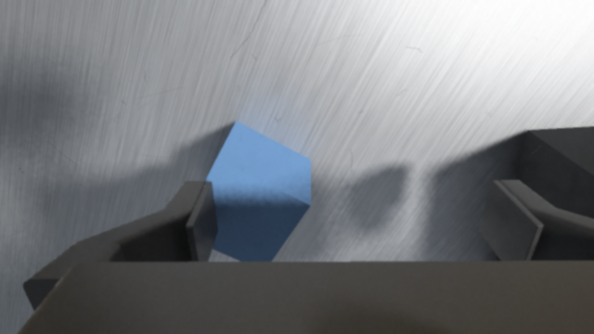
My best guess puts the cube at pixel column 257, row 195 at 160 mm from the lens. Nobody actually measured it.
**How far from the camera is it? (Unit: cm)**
14.3 centimeters.

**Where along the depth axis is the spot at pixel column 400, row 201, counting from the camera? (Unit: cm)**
19.1 centimeters.

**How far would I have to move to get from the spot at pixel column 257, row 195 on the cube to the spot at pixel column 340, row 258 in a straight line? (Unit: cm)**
Straight line: 9 centimeters.

